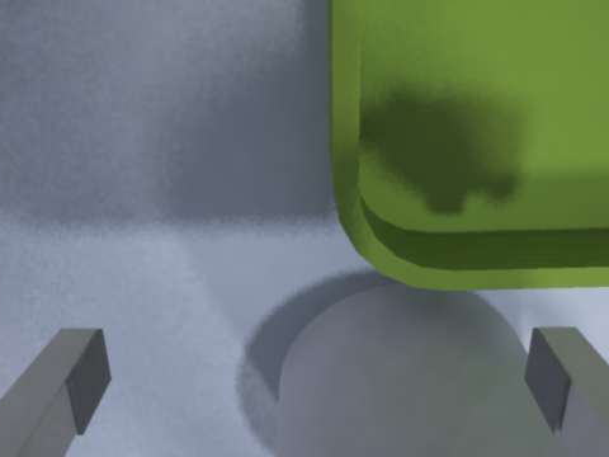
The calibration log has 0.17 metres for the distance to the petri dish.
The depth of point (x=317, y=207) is 0.17 metres.
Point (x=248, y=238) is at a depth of 0.18 metres.
